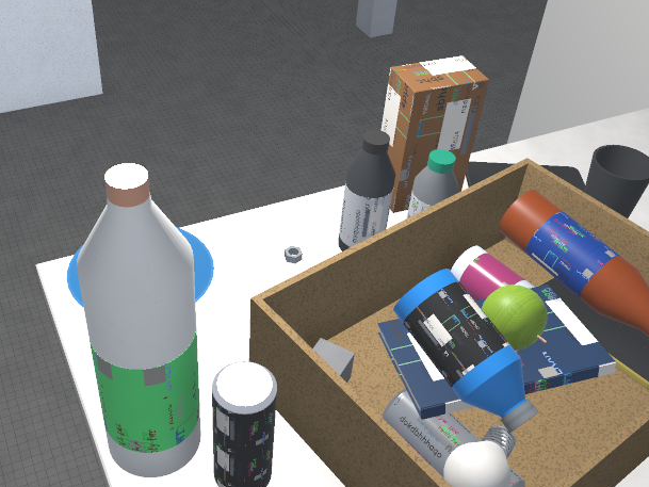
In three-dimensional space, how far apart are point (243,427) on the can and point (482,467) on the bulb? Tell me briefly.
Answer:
I get 19.3 cm.
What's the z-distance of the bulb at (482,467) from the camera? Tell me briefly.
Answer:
Somewhere near 63 cm.
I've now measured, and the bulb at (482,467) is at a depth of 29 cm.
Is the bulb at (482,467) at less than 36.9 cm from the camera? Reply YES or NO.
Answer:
YES
